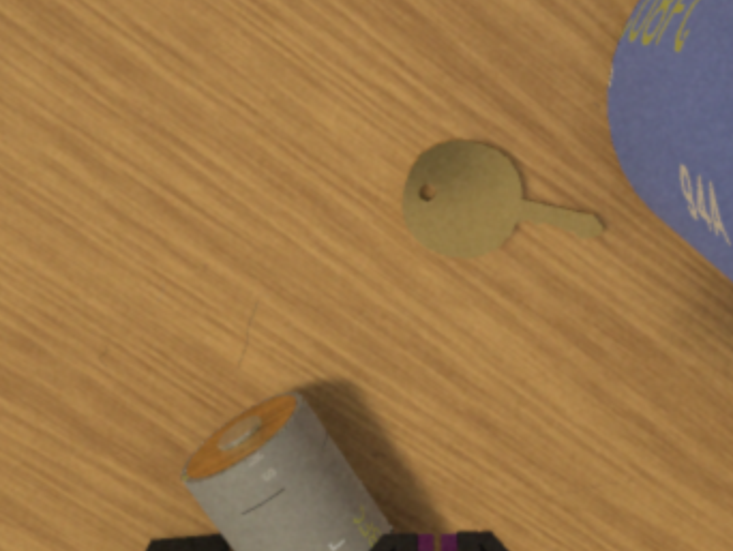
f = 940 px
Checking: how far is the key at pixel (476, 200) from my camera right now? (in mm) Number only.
217
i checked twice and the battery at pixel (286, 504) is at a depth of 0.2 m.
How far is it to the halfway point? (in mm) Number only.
100
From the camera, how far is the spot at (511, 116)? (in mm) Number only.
205
